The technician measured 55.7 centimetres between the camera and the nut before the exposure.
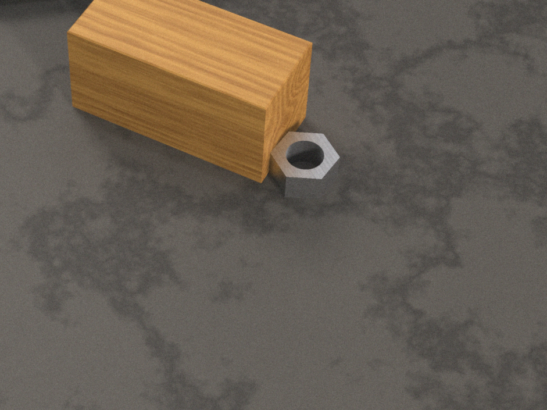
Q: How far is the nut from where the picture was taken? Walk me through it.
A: Depth = 55.7 cm (from the question)
So the depth is 55.7 cm.
